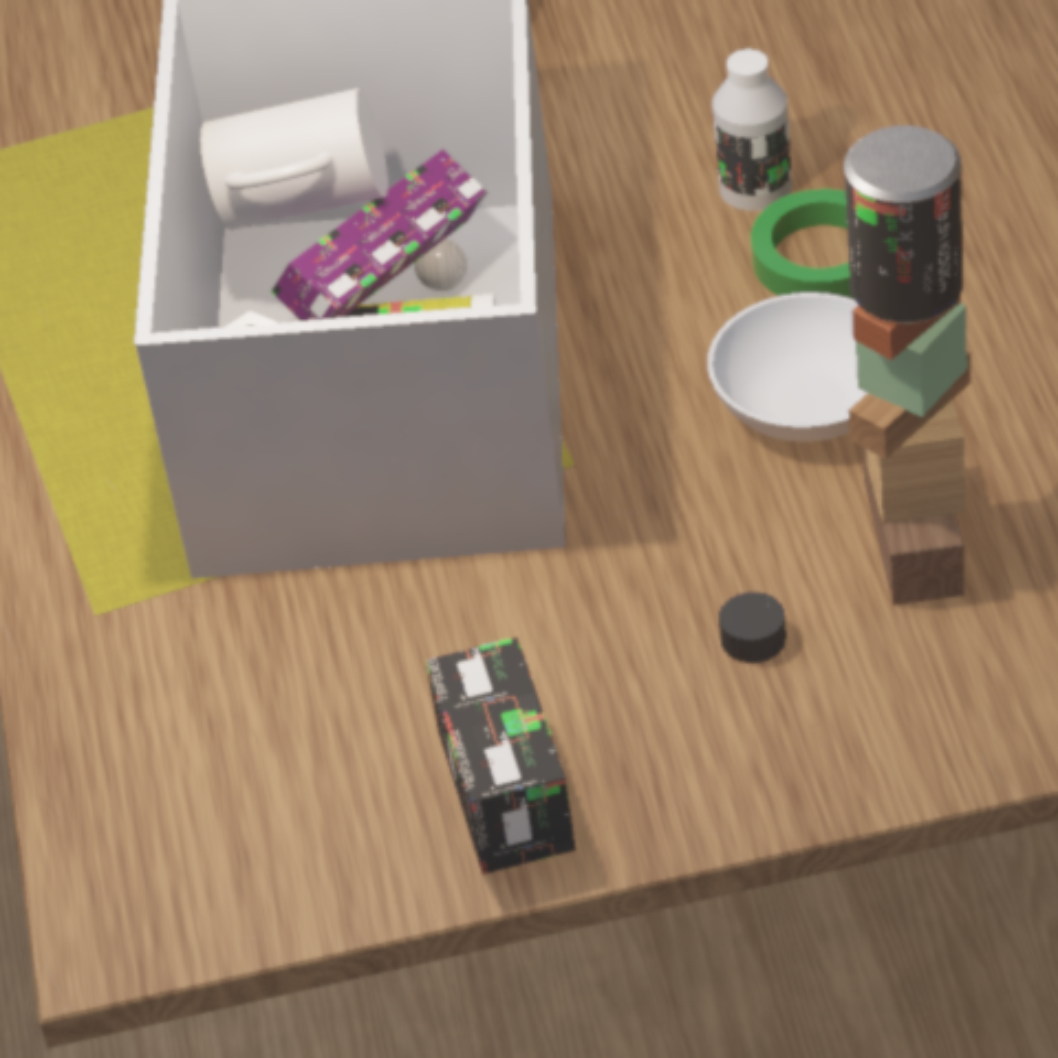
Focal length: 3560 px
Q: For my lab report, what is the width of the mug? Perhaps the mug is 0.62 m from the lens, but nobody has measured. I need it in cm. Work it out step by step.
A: Distance from the camera ≈ 254.9 cm
Edge pixels: (282, 107), (305, 213)
Apparent span = √((305 - 282)² + (213 - 107)²) = 108 px
Actual span = distance from the camera × apparent span / focal length = 254.9 × 108 / 3560 = 7.7 cm
